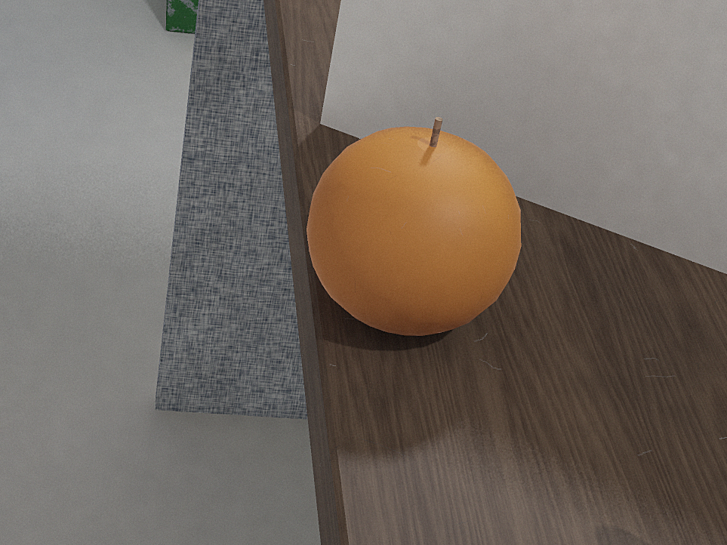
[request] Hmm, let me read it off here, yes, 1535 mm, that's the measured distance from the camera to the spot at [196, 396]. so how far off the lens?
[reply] 1535 mm
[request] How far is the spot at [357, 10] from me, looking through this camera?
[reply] 590 mm
